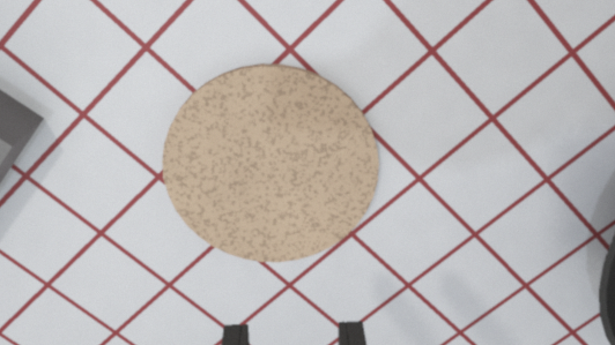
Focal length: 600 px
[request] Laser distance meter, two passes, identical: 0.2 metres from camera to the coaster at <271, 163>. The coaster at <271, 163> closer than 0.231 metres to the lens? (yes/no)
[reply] Yes
